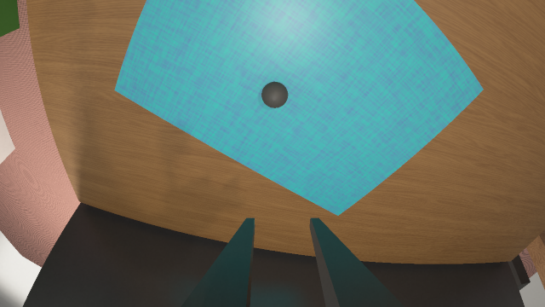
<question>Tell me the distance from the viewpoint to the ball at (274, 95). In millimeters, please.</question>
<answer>397 millimetres</answer>
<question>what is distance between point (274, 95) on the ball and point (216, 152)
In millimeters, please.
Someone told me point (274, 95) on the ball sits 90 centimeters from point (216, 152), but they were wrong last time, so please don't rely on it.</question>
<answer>195 millimetres</answer>
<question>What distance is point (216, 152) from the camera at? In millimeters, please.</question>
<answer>528 millimetres</answer>
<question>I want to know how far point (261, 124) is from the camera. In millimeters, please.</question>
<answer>479 millimetres</answer>
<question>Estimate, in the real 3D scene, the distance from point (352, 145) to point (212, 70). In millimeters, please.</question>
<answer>291 millimetres</answer>
